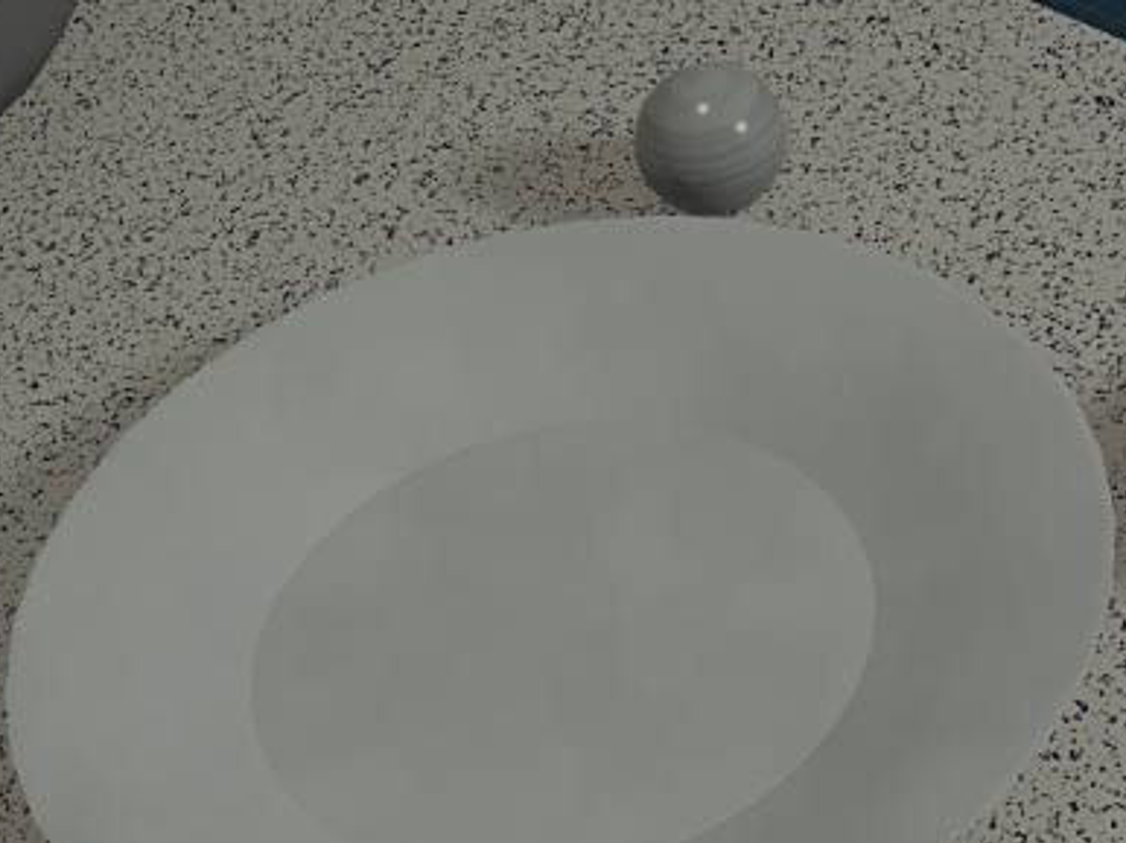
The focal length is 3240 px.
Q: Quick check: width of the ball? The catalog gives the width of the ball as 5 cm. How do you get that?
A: True size ≈ 5.0 cm (as stated)
No estimate is needed, so the answer is 5.0 cm.
